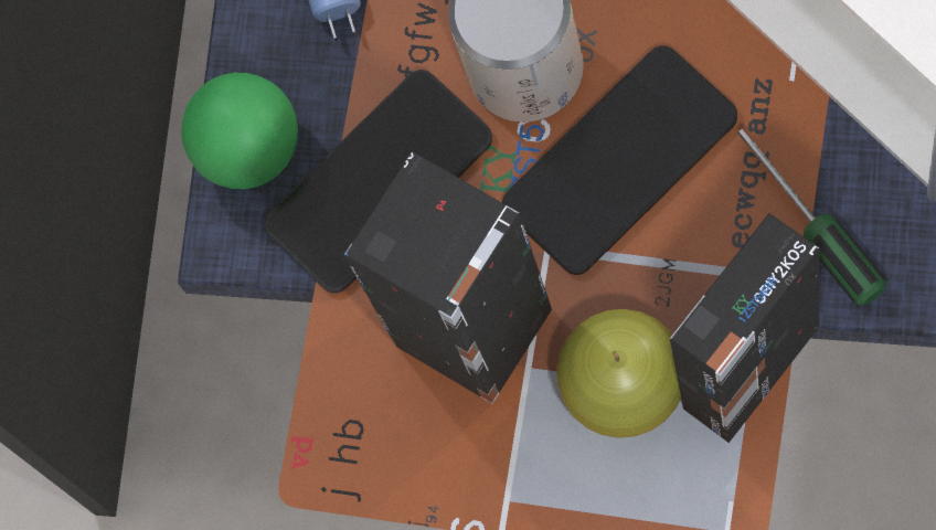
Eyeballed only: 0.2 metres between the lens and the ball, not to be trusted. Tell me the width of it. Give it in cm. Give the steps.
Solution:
Distance ≈ 180.3 cm
Edges: (181, 130), (297, 130)
Apparent size = 297 - 181 = 116 px
Focal length ≈ 2890 px
True size = distance * apparent size / focal length = 180.3 * 116 / 2890 = 7.2 cm
